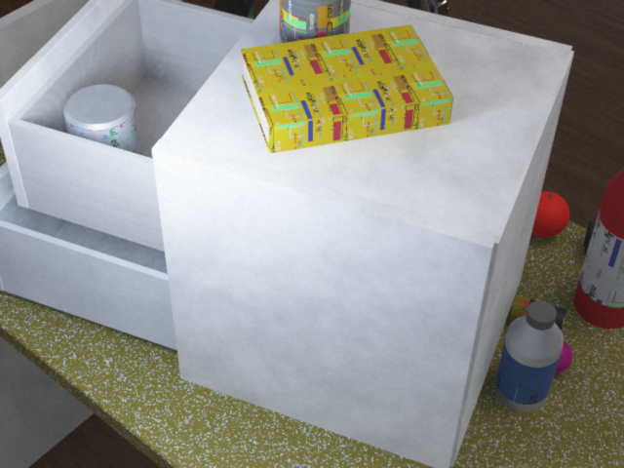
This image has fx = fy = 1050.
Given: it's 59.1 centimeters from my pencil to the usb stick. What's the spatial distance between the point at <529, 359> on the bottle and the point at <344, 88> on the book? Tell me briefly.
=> Close to 36.2 centimeters.
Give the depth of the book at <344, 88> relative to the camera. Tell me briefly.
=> Roughly 96.5 centimeters from the viewpoint.
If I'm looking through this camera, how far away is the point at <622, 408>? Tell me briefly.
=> Looks like 117.8 centimeters.
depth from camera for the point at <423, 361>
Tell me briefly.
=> 100.5 centimeters or so.
